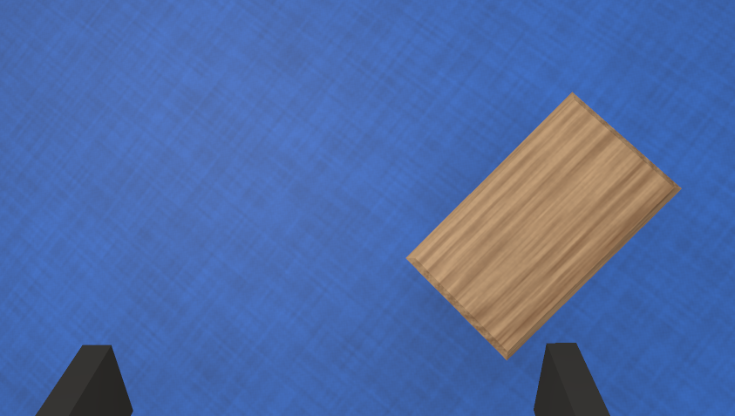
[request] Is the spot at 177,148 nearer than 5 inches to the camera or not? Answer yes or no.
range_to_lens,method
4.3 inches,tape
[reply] yes
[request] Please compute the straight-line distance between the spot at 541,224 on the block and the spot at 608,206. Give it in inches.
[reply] 0.4 inches
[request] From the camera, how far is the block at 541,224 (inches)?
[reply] 3.4 inches.
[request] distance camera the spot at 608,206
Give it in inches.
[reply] The camera is 3.3 inches from the spot at 608,206.
